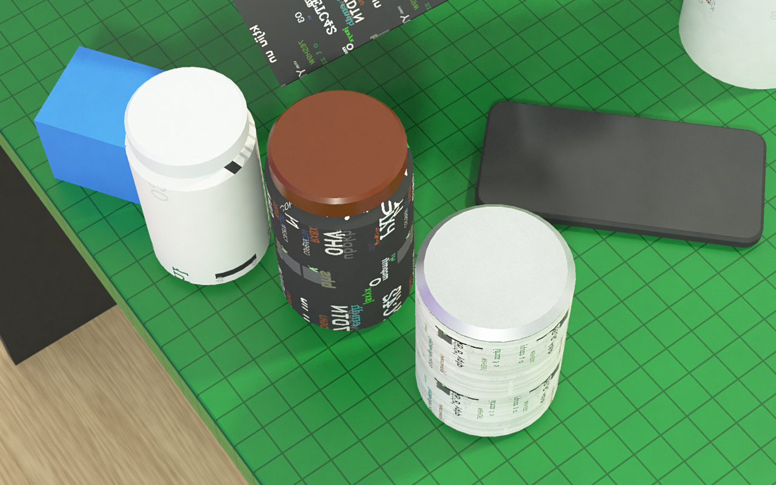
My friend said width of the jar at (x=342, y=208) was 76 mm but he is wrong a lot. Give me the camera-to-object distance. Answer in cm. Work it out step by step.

Physical size ≈ 7.0 cm
Edge pixels: (269, 211), (413, 209)
Apparent size = √((413 - 269)² + (211 - 209)²) = 144 px
Focal length ≈ 1510 px
Distance = focal length · physical size / apparent size = 1510 · 7.0 / 144 = 73.4 cm
